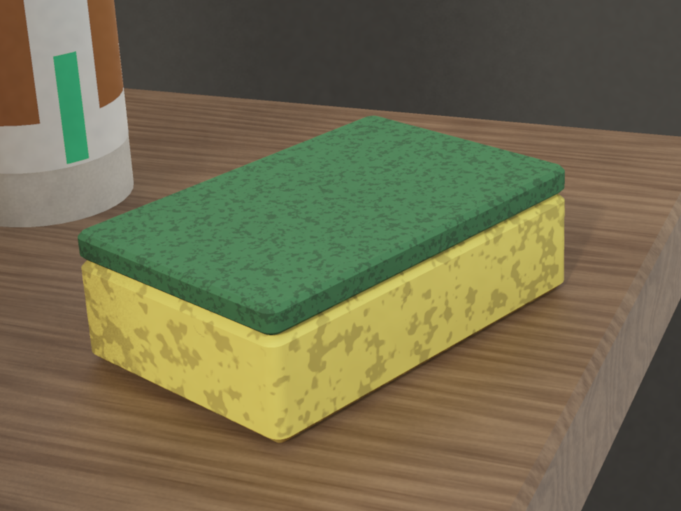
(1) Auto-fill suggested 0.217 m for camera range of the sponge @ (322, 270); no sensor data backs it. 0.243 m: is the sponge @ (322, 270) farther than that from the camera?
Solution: Yes.
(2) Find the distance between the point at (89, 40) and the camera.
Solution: 0.394 m.
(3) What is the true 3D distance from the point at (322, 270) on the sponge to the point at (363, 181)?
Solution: 0.046 m.
